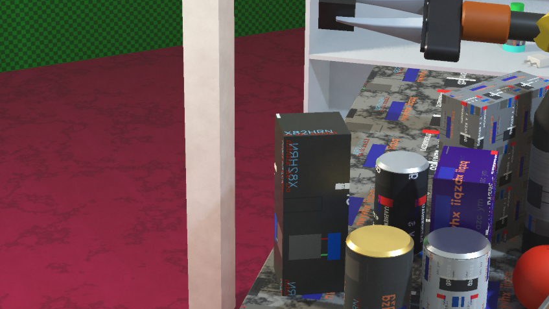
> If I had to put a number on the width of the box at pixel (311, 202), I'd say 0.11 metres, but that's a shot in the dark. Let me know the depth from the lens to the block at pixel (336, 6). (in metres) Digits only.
1.66
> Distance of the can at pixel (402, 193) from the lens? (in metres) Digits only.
1.45
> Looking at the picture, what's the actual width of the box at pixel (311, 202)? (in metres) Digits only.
0.09
